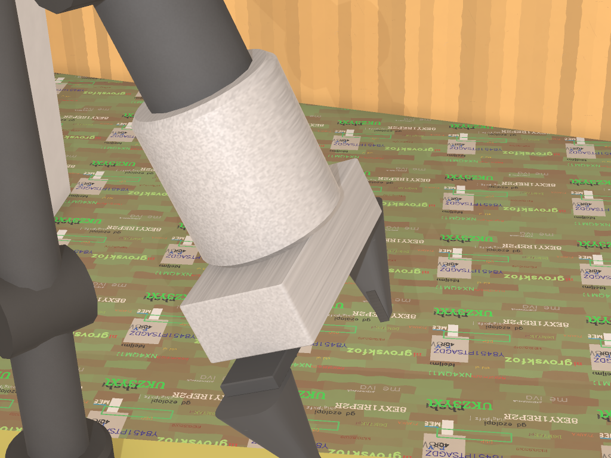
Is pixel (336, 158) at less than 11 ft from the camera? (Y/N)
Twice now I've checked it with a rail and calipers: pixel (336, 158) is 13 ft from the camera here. N
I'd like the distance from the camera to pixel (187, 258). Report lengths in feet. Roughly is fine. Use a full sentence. The distance from the camera to pixel (187, 258) is 11 ft.
